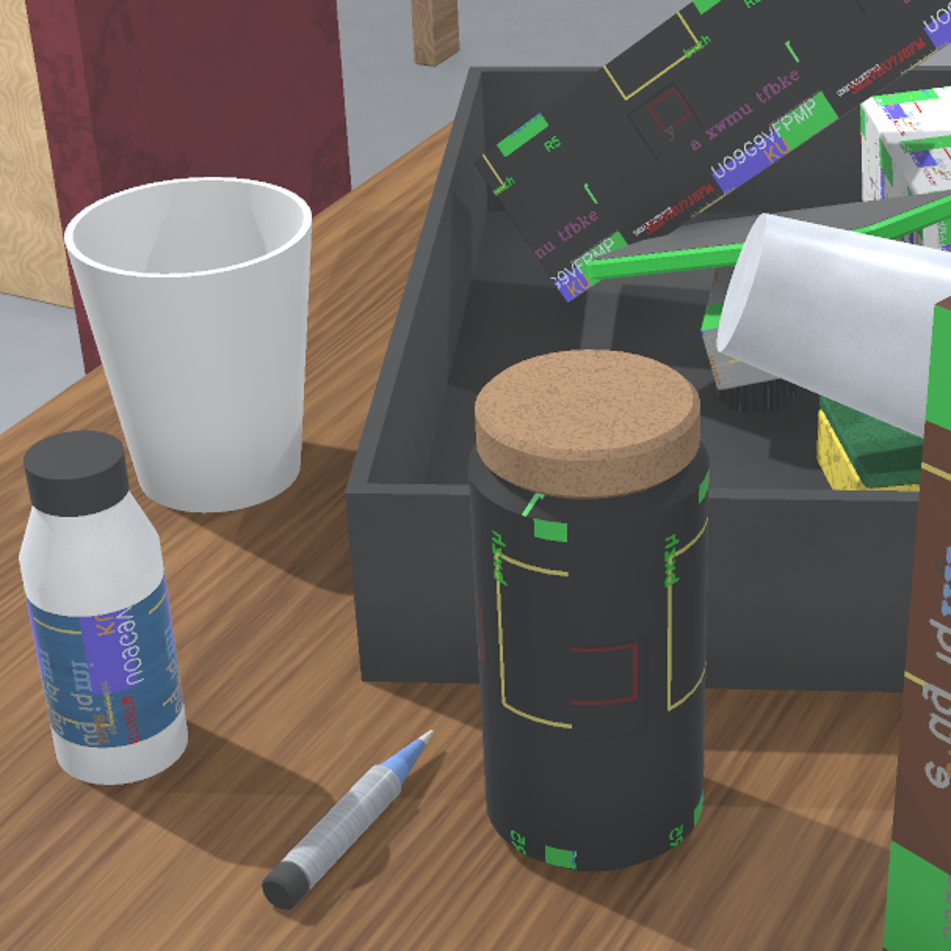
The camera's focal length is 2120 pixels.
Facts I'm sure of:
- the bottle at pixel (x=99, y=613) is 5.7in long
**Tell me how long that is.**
5.7in

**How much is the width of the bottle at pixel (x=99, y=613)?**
2.1in

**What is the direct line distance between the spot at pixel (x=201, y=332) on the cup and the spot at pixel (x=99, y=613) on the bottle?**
7.8in

